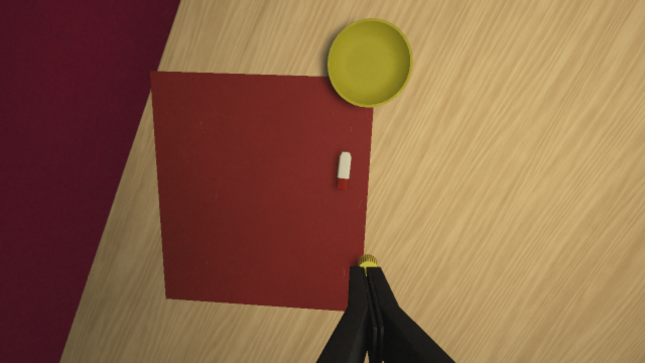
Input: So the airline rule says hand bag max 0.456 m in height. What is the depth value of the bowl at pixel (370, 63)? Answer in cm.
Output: 38.9 centimeters
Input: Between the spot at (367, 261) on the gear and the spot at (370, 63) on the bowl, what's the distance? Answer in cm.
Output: 24.8 centimeters
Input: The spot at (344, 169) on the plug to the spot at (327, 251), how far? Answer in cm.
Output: 11.8 centimeters
